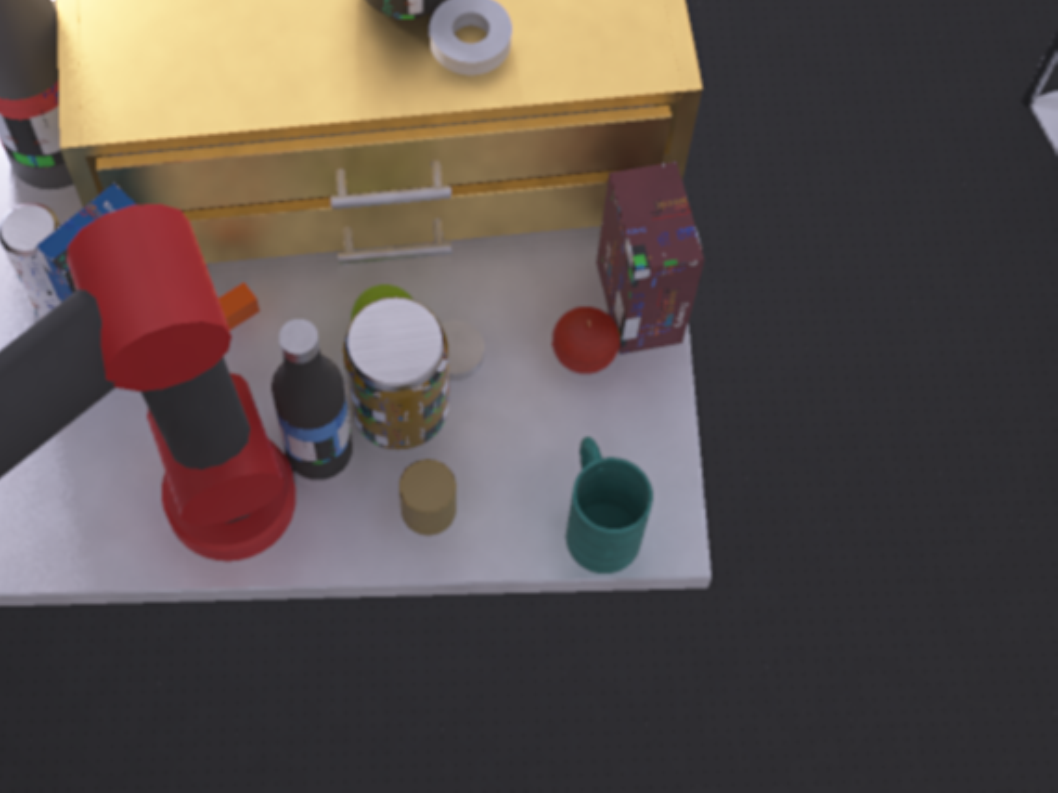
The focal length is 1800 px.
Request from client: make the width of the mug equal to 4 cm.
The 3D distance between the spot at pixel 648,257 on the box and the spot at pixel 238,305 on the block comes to 39 cm.
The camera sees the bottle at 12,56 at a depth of 152 cm.
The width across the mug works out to 7 cm.
